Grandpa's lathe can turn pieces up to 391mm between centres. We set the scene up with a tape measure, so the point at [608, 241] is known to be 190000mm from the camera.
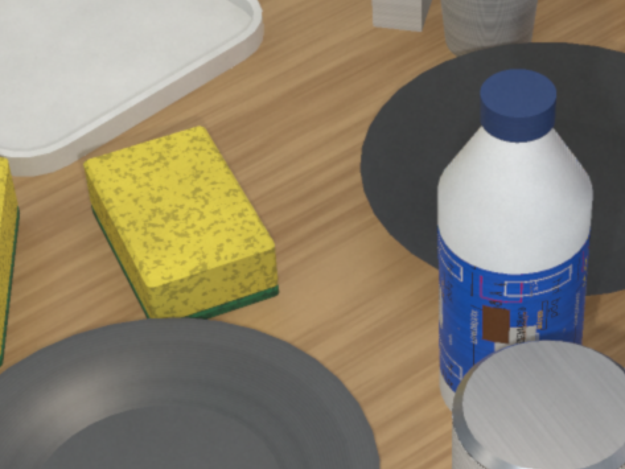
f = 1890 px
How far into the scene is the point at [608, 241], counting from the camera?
That 190000mm doesn't fit this picture. I'd estimate 919mm.

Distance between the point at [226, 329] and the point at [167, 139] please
About 121mm.

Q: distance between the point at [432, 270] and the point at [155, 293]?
About 138mm.

